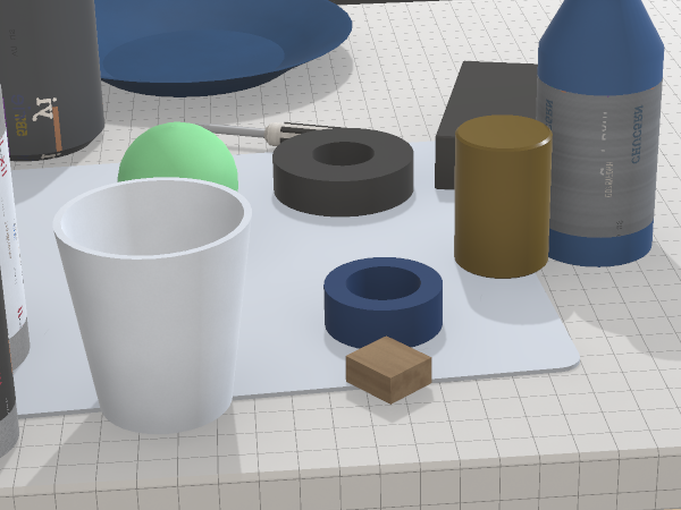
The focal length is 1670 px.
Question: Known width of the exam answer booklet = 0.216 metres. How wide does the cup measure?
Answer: Around 0.064 metres

